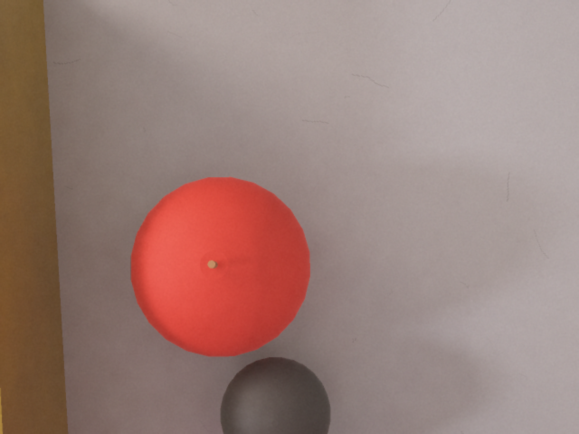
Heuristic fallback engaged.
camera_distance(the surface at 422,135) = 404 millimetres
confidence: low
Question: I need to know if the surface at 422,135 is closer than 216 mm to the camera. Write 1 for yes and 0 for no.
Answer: 0

